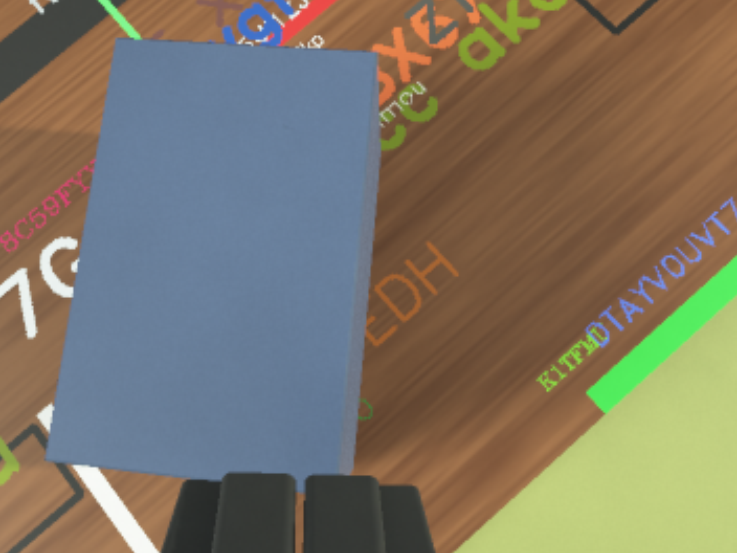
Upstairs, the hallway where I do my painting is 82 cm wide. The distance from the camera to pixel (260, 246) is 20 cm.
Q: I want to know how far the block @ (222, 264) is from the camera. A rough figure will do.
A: ~20 cm
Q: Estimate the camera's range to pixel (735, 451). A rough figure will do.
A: ~28 cm
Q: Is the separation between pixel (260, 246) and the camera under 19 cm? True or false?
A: False
